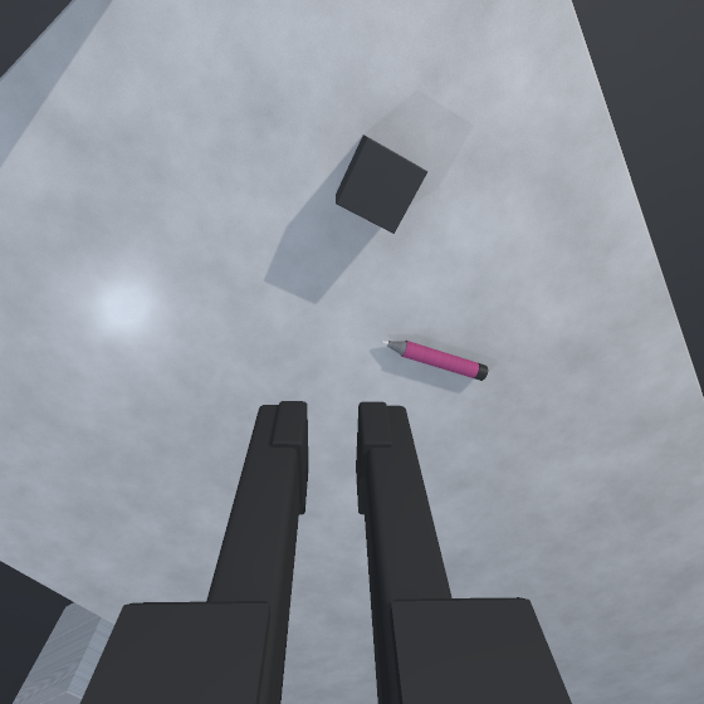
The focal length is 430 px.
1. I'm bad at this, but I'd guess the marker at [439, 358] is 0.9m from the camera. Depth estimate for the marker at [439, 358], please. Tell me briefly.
The camera is 0.363m from the marker at [439, 358].
